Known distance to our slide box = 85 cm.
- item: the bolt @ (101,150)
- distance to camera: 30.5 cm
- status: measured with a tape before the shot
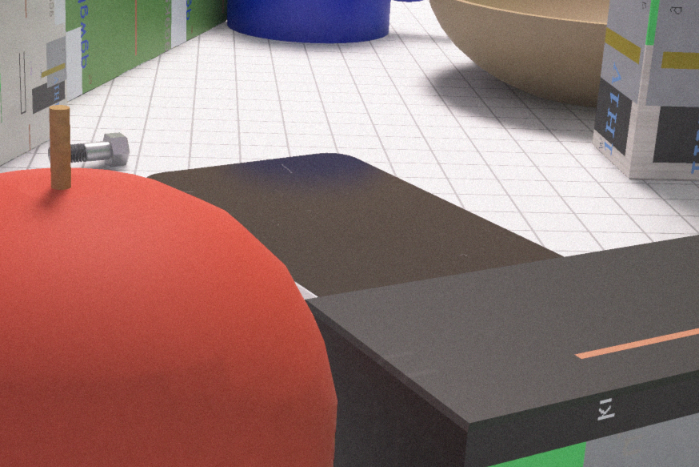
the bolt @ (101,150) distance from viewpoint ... 30.5 cm.
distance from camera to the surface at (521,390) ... 13.8 cm.
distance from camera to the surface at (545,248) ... 25 cm.
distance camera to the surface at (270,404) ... 11.6 cm.
